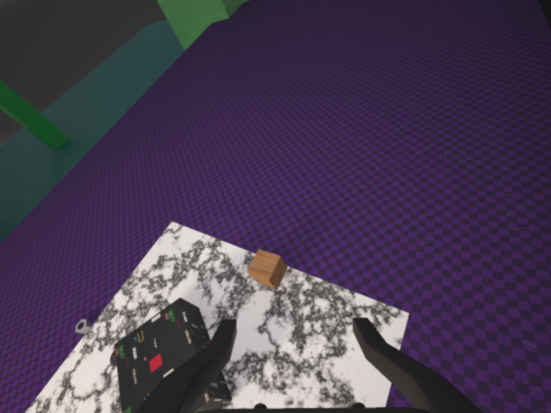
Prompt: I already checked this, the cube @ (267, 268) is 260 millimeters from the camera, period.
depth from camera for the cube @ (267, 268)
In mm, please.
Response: 260 millimeters.

